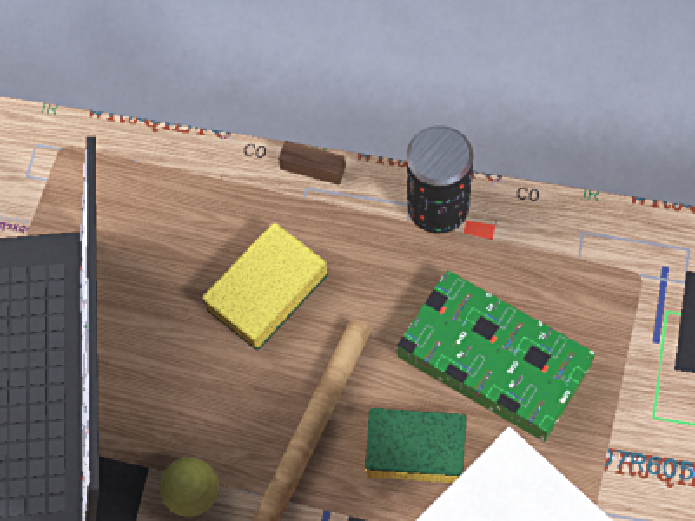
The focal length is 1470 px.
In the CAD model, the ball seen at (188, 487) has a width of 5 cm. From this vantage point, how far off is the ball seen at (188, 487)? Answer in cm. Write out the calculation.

Actual size = 5.0 cm (as stated)
Edge pixels: (160, 487), (218, 487)
Size in the image = 218 - 160 = 58 px
Distance = focal length * actual size / size in the image = 1470 * 5.0 / 58 = 126.7 cm
